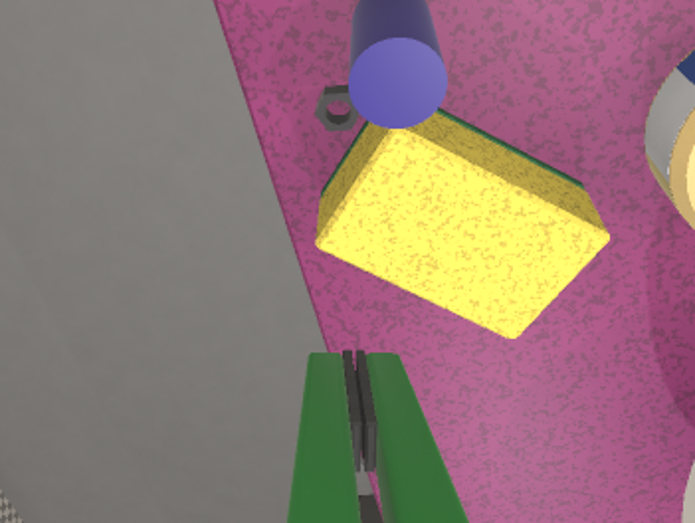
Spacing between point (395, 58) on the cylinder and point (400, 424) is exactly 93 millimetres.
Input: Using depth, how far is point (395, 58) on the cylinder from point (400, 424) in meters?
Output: 0.093 m
